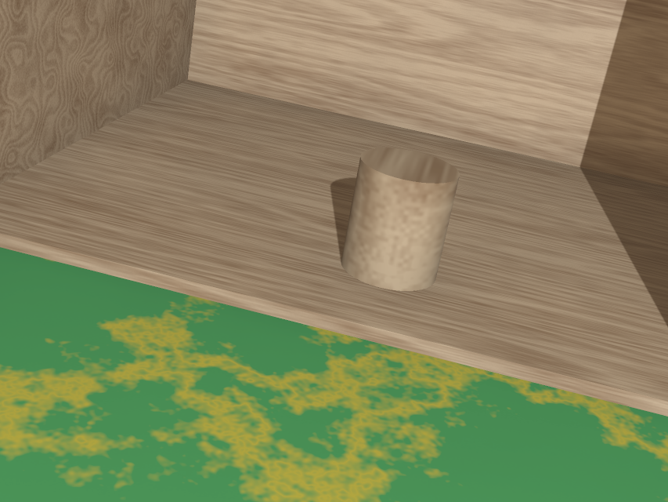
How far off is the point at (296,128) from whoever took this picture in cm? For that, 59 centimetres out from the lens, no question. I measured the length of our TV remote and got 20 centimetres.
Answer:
59 centimetres.
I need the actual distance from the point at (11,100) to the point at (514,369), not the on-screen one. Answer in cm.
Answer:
24.3 centimetres.
